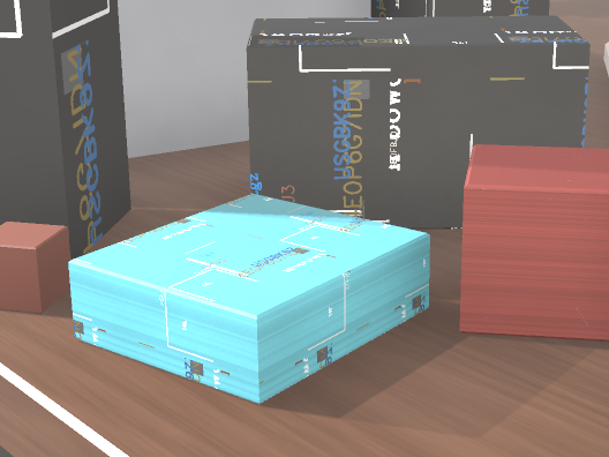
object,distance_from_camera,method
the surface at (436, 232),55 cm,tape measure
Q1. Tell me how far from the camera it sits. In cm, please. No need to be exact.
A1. 55 cm.

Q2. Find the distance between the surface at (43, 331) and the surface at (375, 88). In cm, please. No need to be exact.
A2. Around 18 cm.

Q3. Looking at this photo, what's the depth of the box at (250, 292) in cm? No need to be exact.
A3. Around 40 cm.

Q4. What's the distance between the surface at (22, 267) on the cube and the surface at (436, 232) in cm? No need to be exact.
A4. Around 19 cm.

